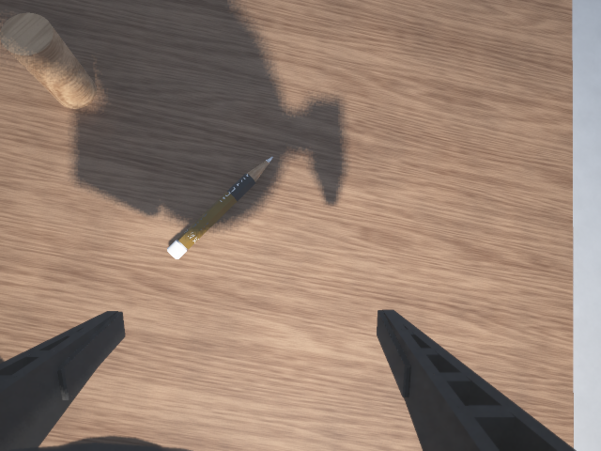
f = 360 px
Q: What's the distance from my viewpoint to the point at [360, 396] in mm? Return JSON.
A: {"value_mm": 222}
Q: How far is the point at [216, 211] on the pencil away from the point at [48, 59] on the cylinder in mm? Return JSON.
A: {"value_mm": 121}
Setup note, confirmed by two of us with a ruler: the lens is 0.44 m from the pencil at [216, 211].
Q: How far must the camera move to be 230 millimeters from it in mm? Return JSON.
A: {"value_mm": 210}
